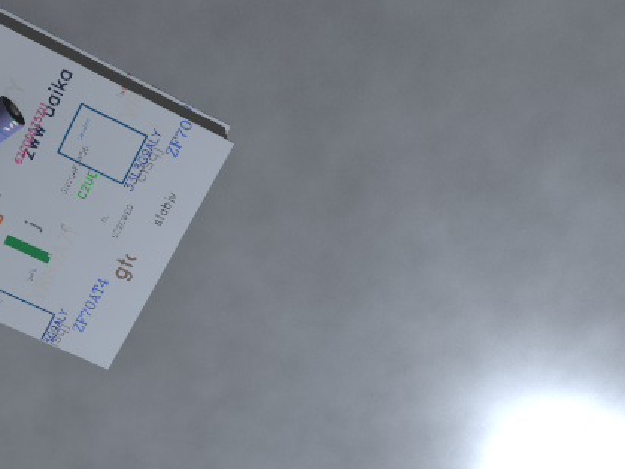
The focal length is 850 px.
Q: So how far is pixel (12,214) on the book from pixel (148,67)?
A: Measured point to point, pixel (12,214) on the book and pixel (148,67) are 0.084m apart.
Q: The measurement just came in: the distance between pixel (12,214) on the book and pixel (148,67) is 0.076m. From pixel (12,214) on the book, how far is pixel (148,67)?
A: Pixel (12,214) on the book and pixel (148,67) are 0.076m apart.
